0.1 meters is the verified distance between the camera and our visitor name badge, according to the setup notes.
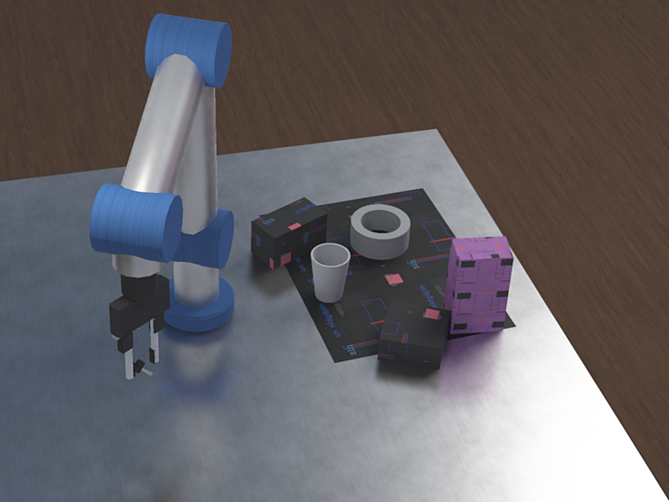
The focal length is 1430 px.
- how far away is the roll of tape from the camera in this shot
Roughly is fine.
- 2.7 meters
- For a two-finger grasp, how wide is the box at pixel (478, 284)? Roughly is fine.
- 0.1 meters
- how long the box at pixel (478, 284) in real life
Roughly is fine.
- 0.2 meters
